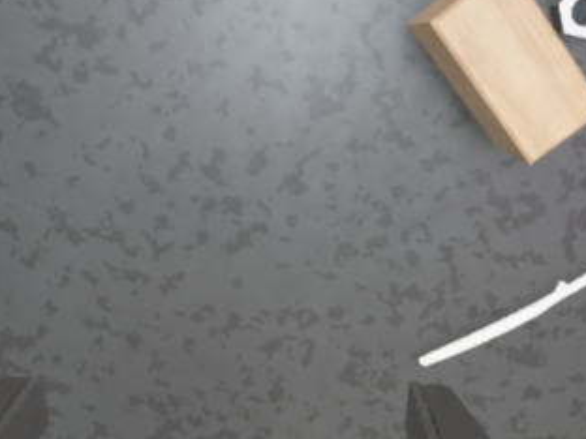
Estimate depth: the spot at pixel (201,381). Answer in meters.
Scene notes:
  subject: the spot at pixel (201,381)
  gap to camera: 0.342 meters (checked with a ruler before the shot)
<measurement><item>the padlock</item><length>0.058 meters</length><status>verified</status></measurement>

0.342

